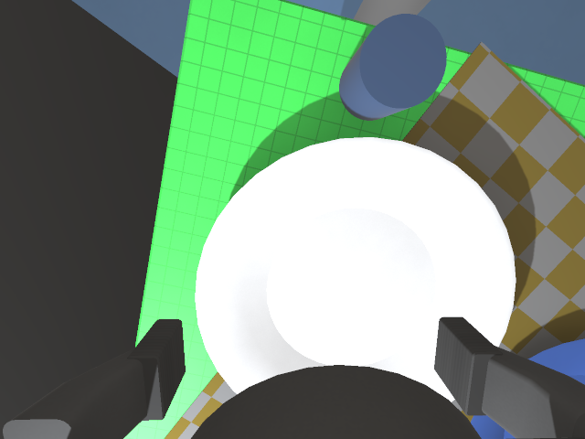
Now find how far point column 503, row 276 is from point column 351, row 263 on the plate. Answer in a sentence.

My estimate is 9.8 centimetres.

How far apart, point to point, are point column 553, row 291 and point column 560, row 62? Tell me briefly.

Estimated: 123.9 centimetres.

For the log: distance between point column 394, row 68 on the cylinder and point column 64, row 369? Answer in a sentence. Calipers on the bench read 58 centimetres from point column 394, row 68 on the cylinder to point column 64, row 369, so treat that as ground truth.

That's given as 58 centimetres.

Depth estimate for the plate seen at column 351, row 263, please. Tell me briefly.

21.7 centimetres.

